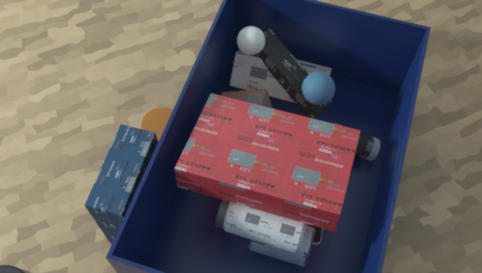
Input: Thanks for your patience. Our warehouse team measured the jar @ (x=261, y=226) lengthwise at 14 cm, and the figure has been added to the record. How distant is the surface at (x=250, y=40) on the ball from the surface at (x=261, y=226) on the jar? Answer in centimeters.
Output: 34.1 cm
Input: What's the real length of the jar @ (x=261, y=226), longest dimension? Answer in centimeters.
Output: 14 cm
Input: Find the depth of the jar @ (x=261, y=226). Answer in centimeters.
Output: 85.6 cm
